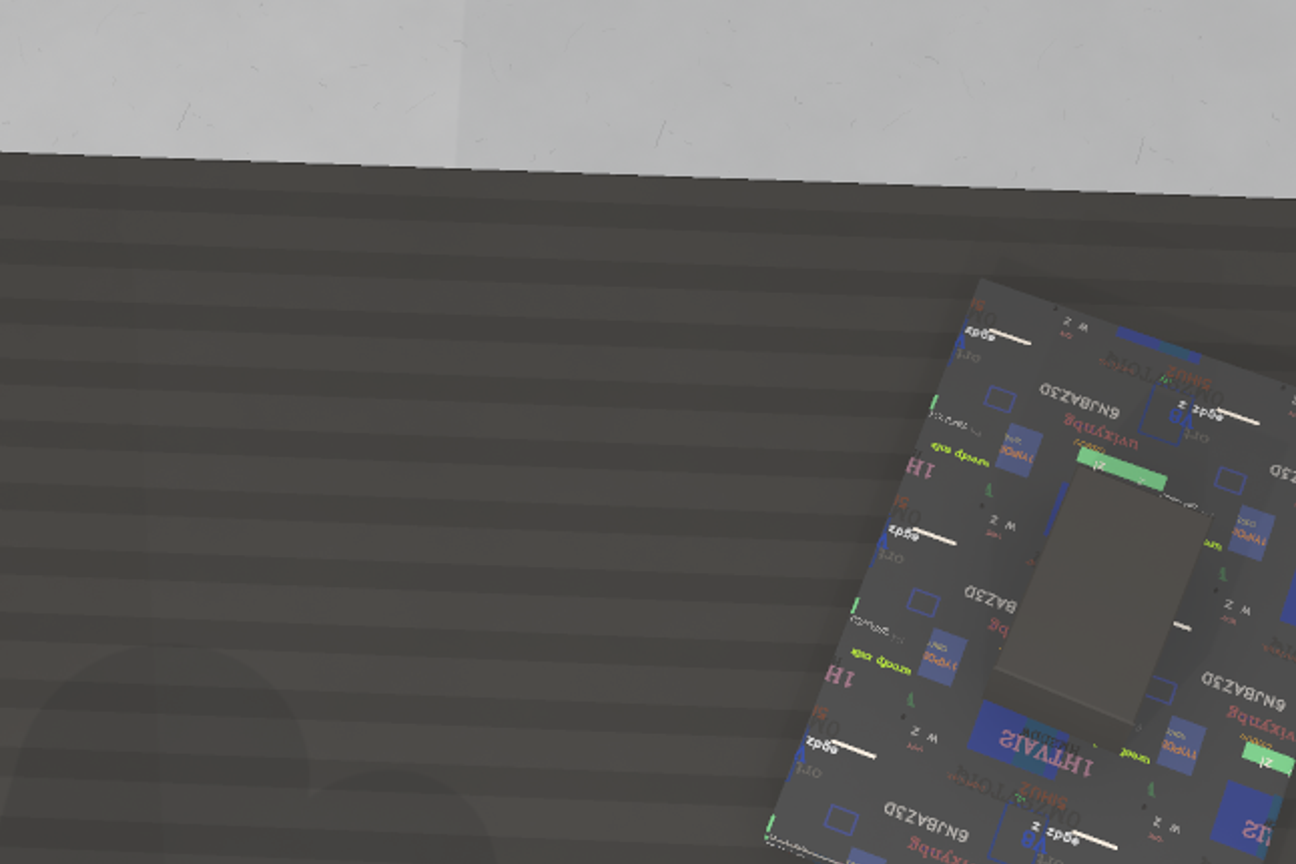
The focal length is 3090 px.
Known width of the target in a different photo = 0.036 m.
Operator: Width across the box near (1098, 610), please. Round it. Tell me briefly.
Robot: For the box near (1098, 610), the width is 0.05 m.
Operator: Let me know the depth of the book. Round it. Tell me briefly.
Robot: The z-distance from the camera to the book is 1.05 m.
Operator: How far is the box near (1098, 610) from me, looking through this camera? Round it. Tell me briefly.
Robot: Along the camera's viewing axis, the box near (1098, 610) is 1.03 m out.
